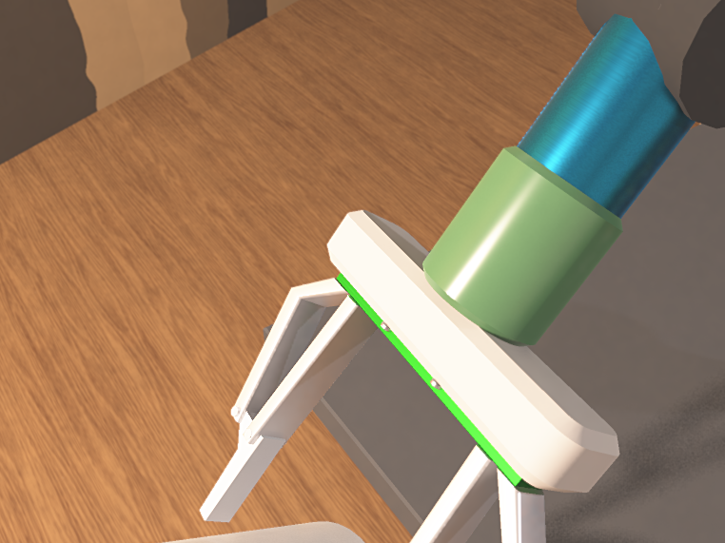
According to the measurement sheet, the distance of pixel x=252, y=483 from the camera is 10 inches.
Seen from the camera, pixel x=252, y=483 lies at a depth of 10 inches.
